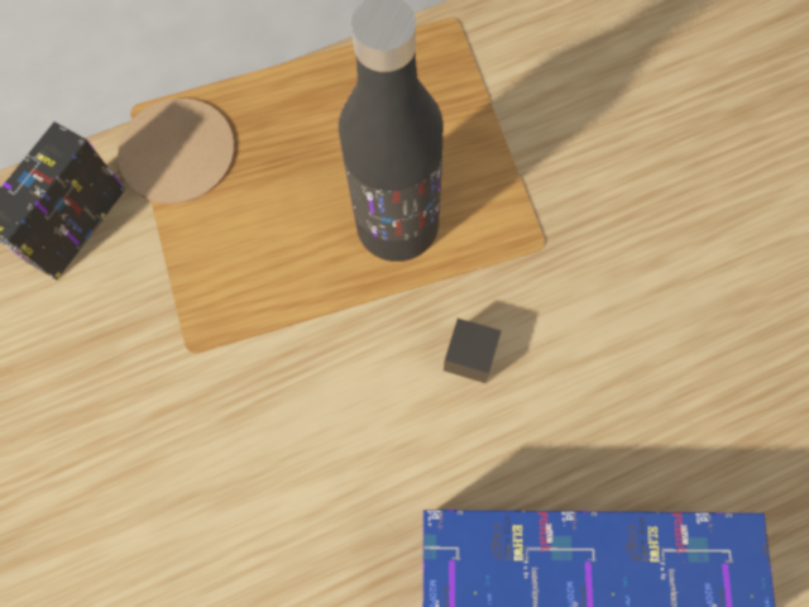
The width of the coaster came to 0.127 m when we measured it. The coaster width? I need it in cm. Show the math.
Actual span ≈ 12.7 cm (given)
No estimate is needed, so the answer is 12.7 cm.
